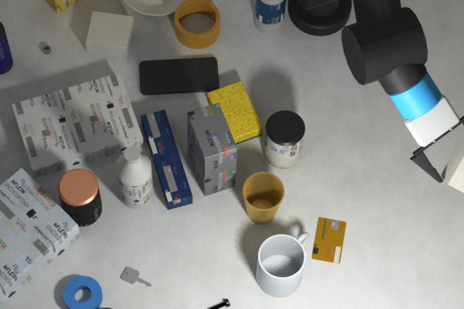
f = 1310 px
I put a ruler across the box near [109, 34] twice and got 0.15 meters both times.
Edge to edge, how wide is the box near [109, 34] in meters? The physical width of the box near [109, 34] comes out to 0.15 meters.
